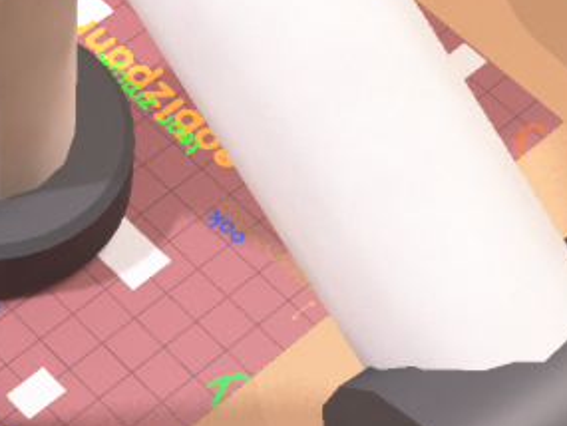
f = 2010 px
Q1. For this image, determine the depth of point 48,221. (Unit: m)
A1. 0.727 m

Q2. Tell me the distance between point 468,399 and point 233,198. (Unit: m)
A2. 0.276 m

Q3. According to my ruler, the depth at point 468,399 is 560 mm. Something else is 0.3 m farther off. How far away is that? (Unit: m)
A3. 0.86 m

